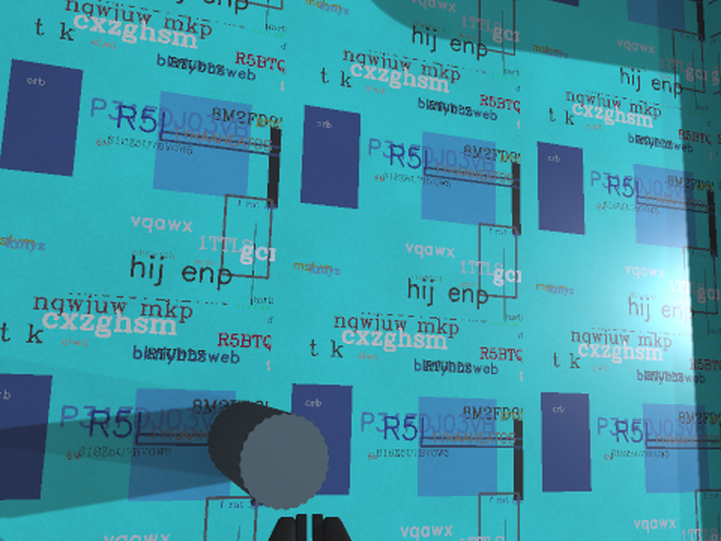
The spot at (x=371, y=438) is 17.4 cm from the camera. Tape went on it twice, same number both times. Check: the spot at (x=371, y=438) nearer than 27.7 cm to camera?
Yes.
